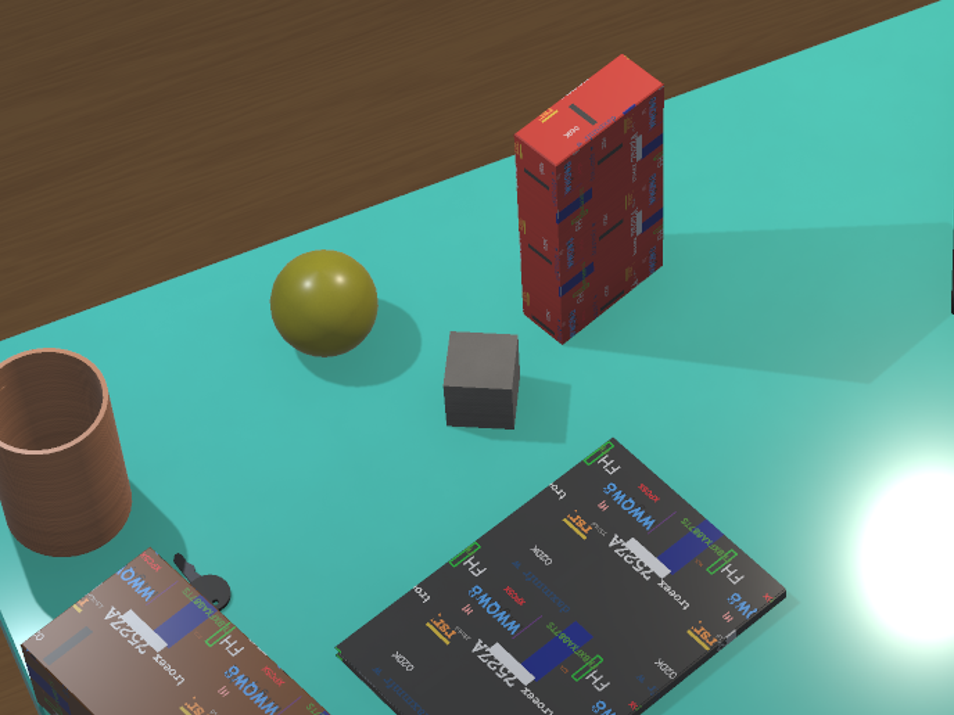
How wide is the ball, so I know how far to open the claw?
~0.07 m

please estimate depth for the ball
~1.99 m

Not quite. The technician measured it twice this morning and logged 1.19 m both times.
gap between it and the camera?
1.19 m

